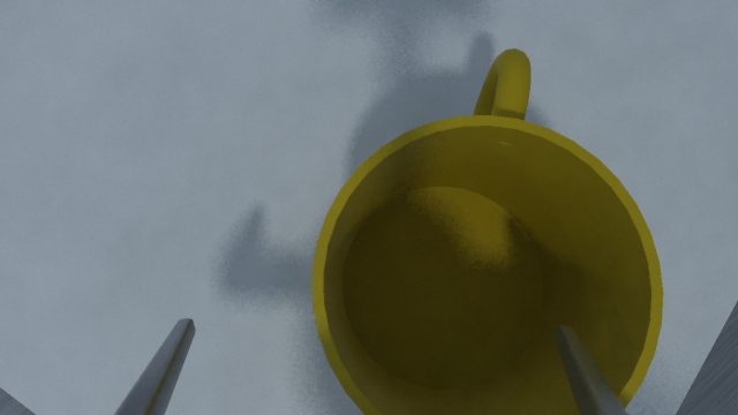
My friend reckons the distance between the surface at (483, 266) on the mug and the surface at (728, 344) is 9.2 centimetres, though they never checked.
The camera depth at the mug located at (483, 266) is 21 centimetres.
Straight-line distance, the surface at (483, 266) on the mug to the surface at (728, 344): 10.7 centimetres.
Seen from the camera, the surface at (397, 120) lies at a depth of 22.5 centimetres.
